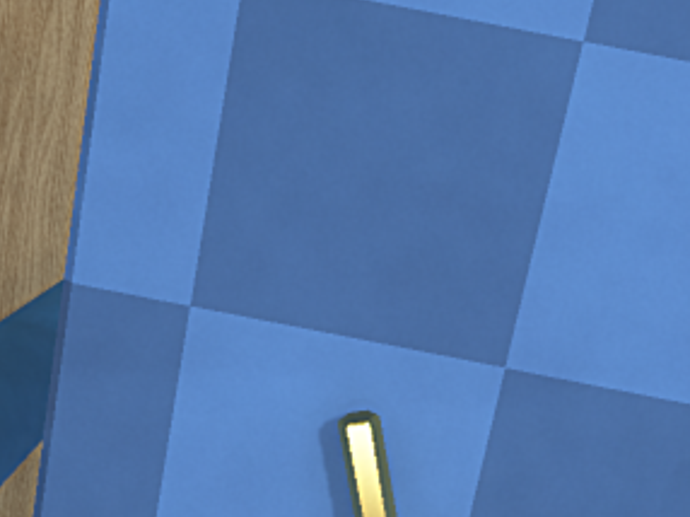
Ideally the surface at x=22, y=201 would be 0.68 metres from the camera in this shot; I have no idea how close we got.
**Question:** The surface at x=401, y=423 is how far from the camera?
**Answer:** 0.168 metres

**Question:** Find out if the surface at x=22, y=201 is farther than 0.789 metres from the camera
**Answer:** Yes

